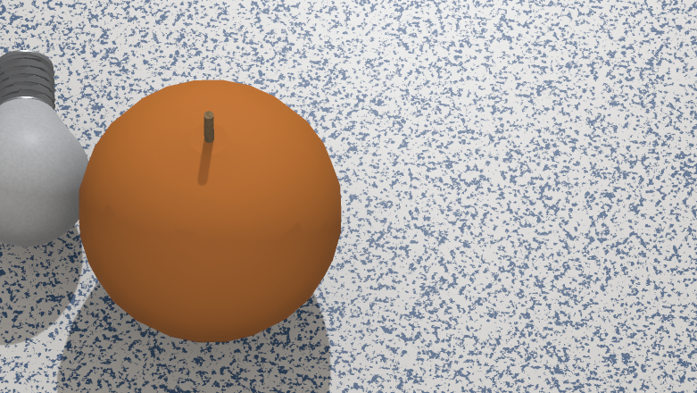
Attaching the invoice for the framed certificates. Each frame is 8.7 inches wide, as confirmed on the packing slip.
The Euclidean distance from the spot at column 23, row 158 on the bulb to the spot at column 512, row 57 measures 5.9 inches.
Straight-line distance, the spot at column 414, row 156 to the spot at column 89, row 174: 4.1 inches.
